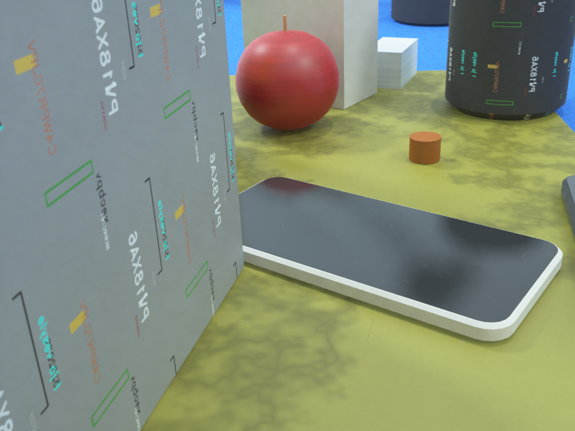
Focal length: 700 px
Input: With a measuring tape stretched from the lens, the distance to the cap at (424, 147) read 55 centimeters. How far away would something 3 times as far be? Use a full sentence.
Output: That would be 165 centimeters.
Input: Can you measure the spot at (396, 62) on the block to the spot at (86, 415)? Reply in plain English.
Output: Straight-line distance, the spot at (396, 62) on the block to the spot at (86, 415): 57.7 centimeters.
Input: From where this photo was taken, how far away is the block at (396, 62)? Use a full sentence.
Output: Measured from the camera, the block at (396, 62) is 74.4 centimeters away.
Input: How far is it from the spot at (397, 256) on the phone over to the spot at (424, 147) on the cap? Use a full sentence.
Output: Going straight from the spot at (397, 256) on the phone to the spot at (424, 147) on the cap covers 17.4 centimeters.
